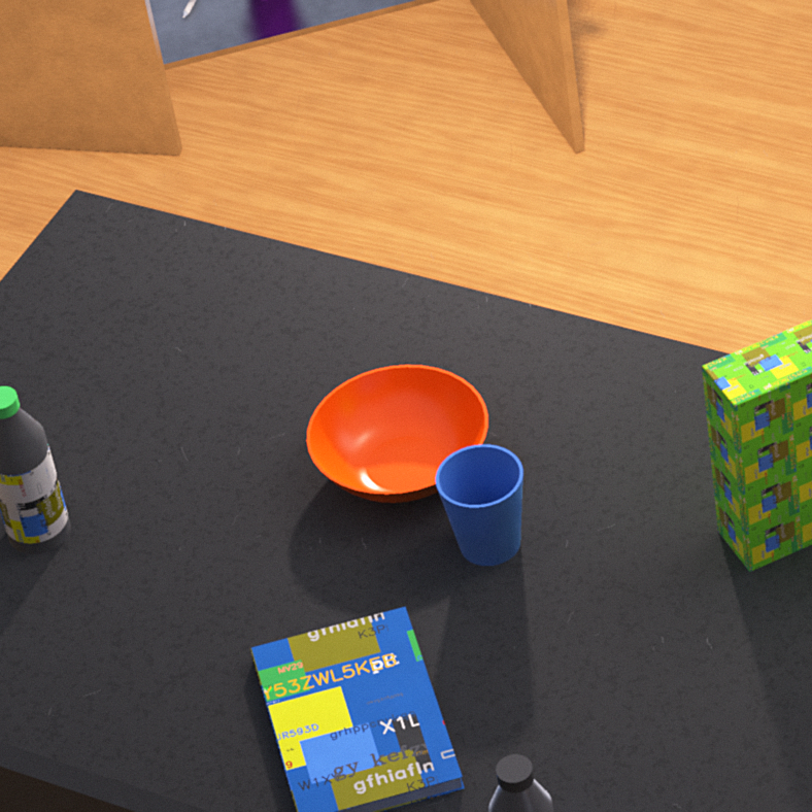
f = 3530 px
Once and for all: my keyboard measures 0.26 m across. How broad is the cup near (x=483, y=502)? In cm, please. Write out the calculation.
Depth ≈ 321.1 cm
Opposite edges: (444, 504), (521, 504)
Apparent span = 521 - 444 = 77 px
Real span = depth × apparent span / focal length = 321.1 × 77 / 3530 = 7.0 cm
